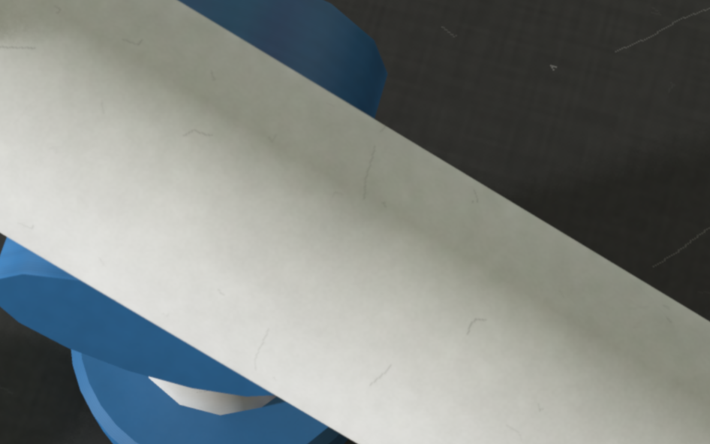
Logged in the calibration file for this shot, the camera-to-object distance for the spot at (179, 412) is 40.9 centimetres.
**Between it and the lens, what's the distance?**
40.9 centimetres

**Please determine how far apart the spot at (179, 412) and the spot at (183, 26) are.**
Approximately 17.9 centimetres

